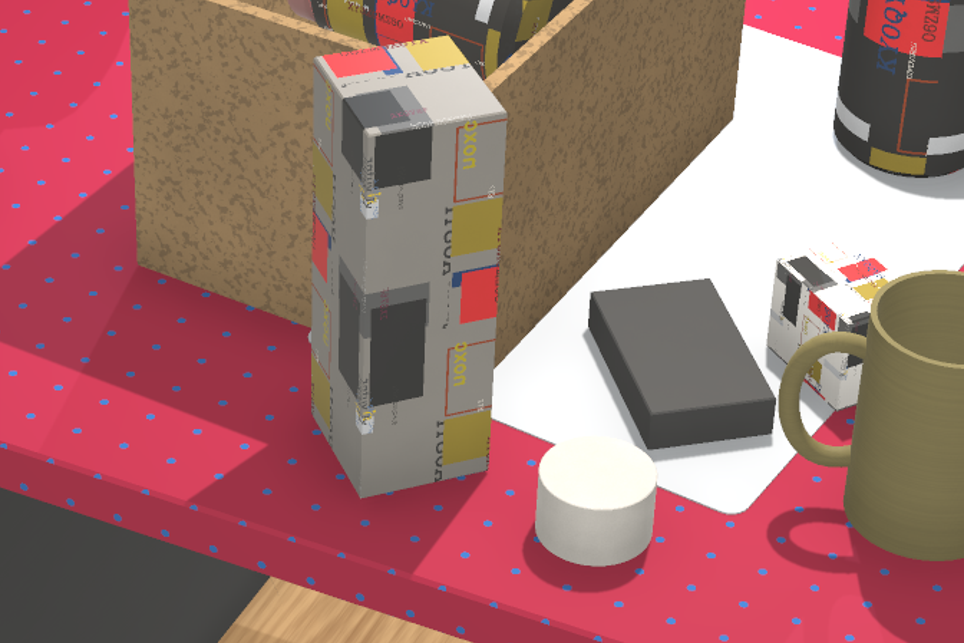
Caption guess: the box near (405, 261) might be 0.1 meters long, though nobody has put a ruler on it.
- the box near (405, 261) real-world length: 0.2 meters
